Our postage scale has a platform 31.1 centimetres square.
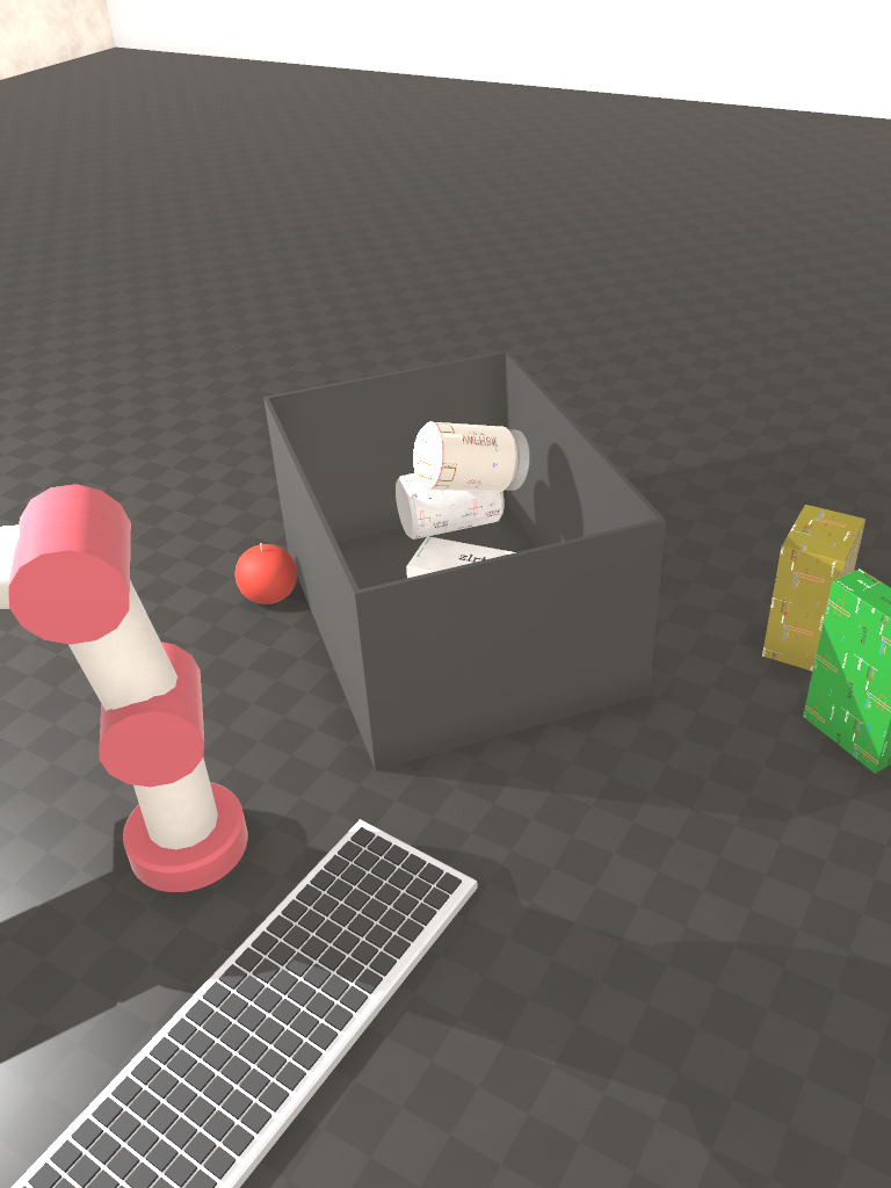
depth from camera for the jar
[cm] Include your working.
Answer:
Actual size ≈ 12.6 cm
Edge pixels: (413, 454), (529, 461)
Size in pixels = √((529 − 413)² + (461 − 454)²) = 116 px
Focal length ≈ 1090 px
Depth = focal length × actual size ÷ size in pixels = 1090 × 12.6 ÷ 116 = 118.4 cm
